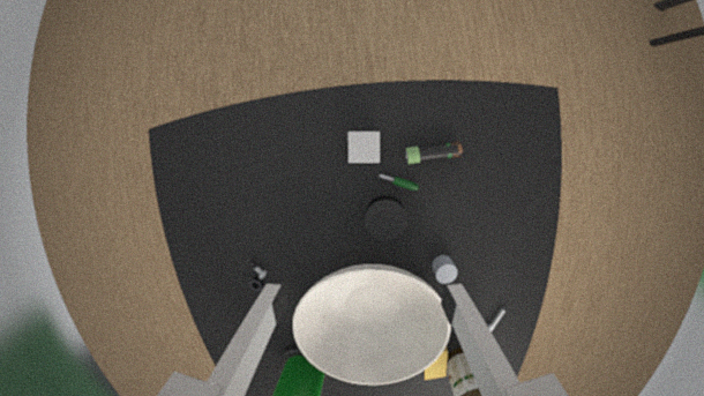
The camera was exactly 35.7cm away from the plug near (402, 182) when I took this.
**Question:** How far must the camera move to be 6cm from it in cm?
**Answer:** It works out to 29.7cm.

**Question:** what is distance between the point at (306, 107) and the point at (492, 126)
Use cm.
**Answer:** I get 27.5cm.

